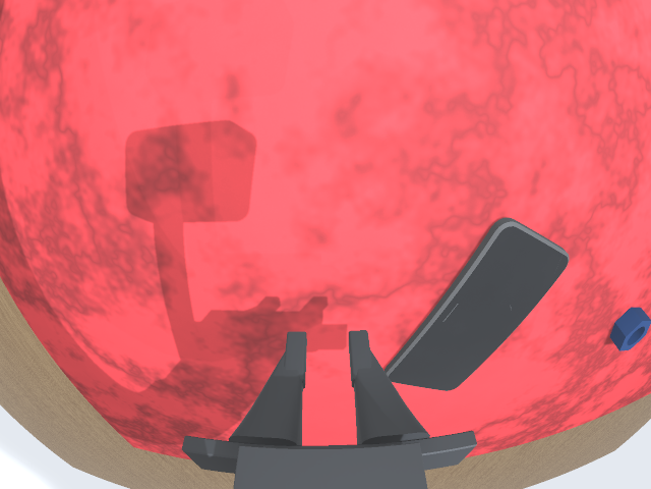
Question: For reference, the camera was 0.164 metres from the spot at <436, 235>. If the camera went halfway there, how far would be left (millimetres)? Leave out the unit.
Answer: 82

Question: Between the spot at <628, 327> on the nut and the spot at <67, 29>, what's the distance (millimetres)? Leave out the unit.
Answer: 459

